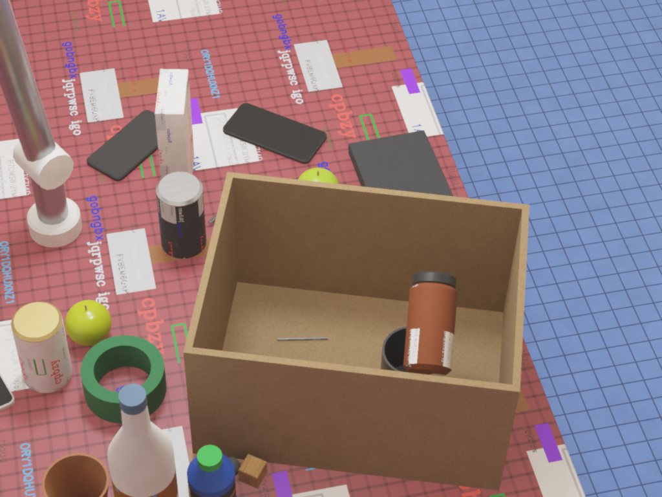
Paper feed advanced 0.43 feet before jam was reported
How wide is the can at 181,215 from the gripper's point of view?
Just about 0.2 feet.
